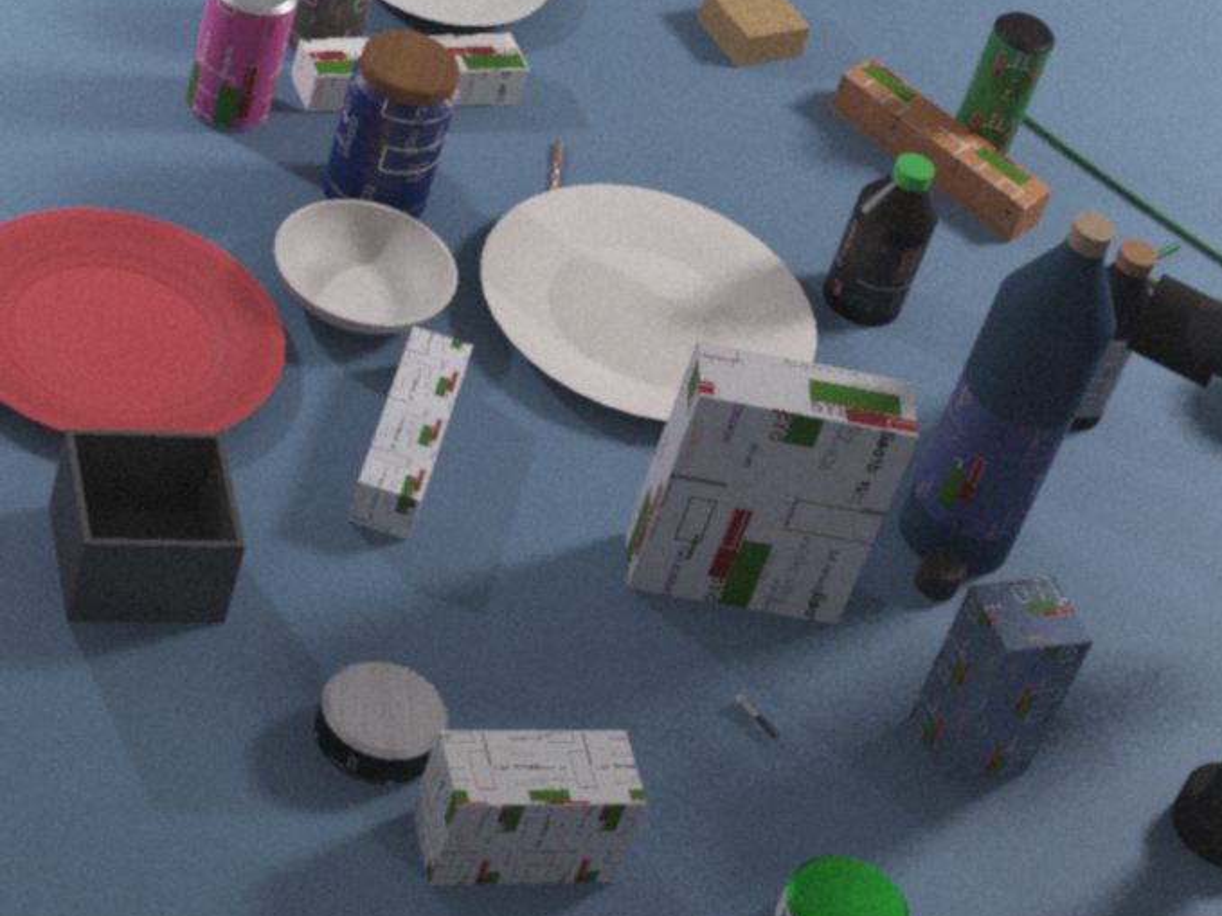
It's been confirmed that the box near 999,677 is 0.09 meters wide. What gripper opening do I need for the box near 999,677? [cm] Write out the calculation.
True size ≈ 9.0 cm (as stated)
Answer: 9.0 cm
